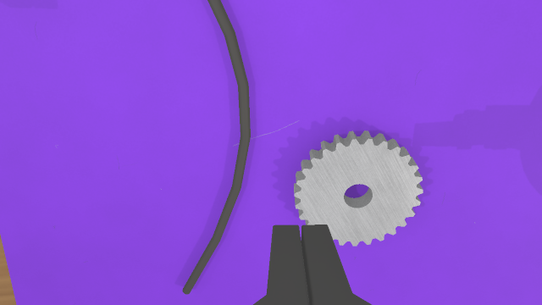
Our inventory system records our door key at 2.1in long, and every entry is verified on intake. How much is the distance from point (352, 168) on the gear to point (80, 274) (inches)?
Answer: 6.1in
